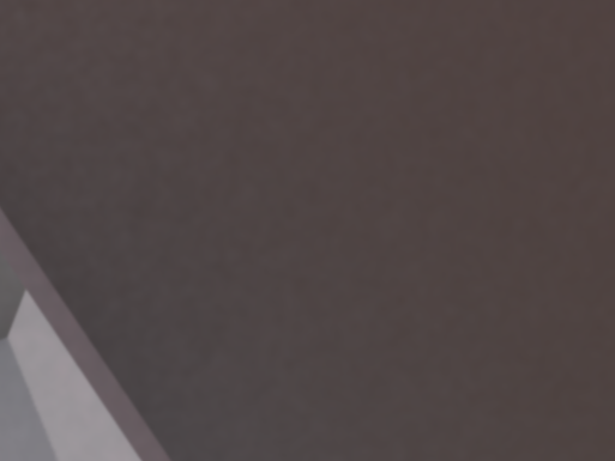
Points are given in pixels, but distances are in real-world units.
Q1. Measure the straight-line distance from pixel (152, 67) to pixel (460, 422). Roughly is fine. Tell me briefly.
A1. As the crow flies, pixel (152, 67) to pixel (460, 422) is 11 cm.

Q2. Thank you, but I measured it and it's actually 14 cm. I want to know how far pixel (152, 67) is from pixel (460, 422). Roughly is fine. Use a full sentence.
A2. The segment joining pixel (152, 67) and pixel (460, 422) has a length of 14 cm.

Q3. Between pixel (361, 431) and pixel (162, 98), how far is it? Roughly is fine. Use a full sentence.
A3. A string stretched from pixel (162, 98) to pixel (361, 431) would measure 11 cm.

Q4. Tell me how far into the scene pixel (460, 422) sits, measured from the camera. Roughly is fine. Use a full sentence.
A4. Relative to the camera, pixel (460, 422) sits at a depth of 90 cm.

